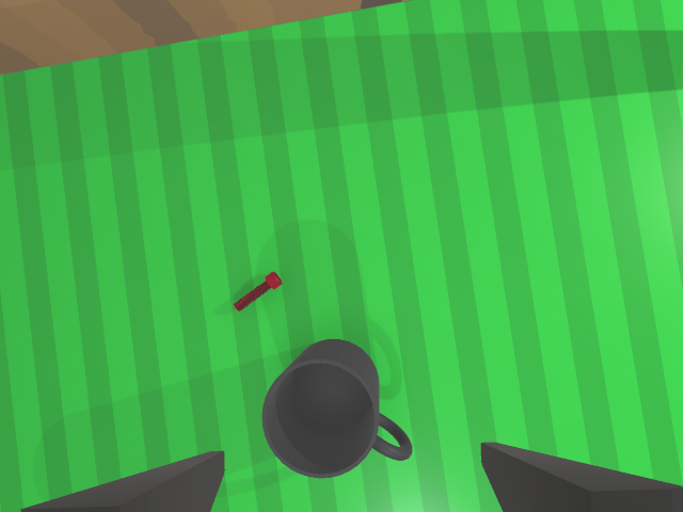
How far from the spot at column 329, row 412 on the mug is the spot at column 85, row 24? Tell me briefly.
Roughly 0.62 m in a straight line.
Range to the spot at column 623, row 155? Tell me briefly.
About 0.45 m from the camera.
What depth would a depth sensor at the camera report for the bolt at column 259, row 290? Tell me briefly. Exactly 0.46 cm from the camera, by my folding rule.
0.46 cm can't be right. It looks like about 0.46 m.
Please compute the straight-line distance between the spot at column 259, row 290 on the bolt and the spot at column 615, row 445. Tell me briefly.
It comes to 0.36 m.
